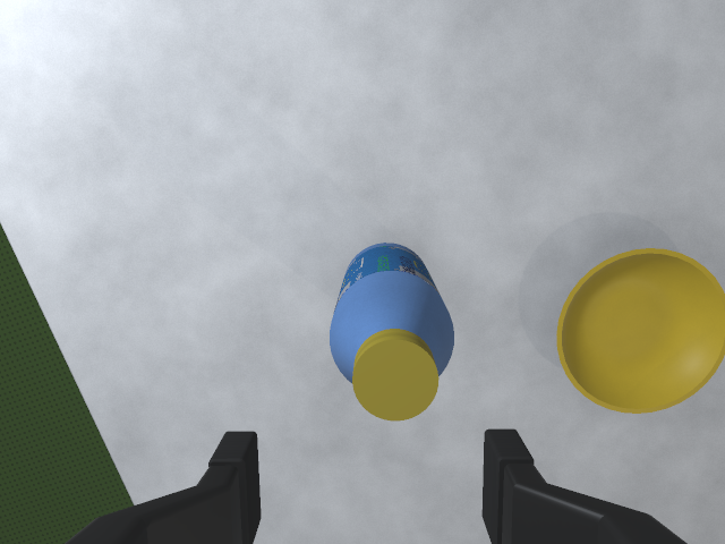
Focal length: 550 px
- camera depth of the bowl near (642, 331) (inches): 13.5
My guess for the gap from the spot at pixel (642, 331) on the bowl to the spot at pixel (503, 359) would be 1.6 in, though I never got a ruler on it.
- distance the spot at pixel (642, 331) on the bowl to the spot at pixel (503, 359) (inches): 3.4
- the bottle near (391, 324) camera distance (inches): 8.2
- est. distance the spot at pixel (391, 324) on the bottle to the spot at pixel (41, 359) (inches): 49.8
